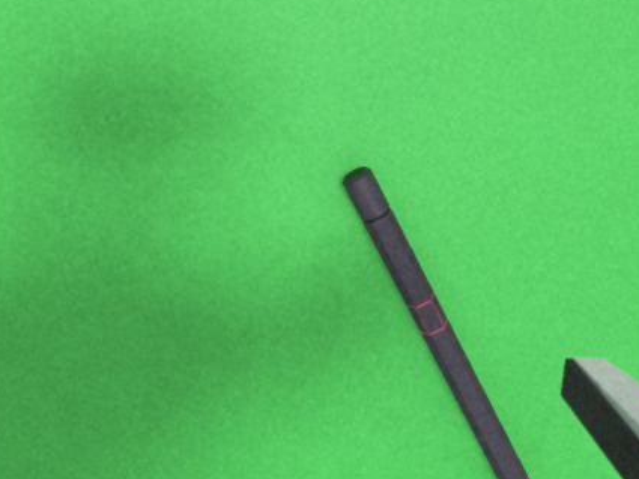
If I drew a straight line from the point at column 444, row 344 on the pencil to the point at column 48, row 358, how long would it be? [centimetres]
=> 10.8 centimetres
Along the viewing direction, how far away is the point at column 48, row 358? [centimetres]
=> 21.7 centimetres
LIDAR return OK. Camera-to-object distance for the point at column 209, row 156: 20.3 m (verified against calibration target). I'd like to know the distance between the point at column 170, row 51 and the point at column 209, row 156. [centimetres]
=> 2.9 centimetres
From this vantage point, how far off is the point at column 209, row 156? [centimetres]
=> About 20.3 centimetres, going by the photo. Is 20.3 m a typo?
